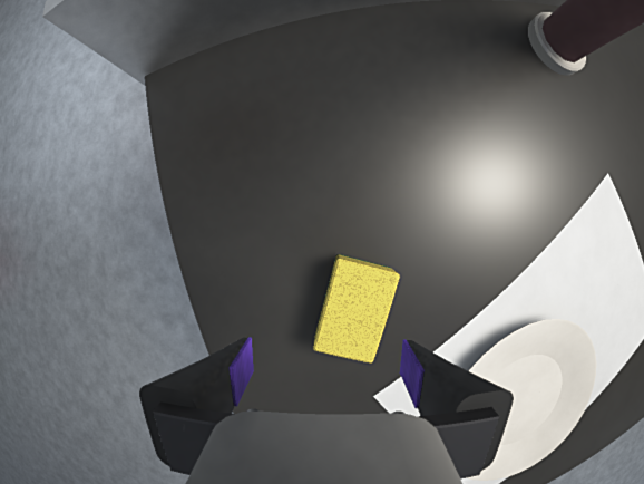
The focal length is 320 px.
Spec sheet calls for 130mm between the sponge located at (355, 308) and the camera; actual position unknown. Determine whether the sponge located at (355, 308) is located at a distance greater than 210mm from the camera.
yes

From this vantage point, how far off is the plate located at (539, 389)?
309mm

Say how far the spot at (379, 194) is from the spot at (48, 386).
1792mm

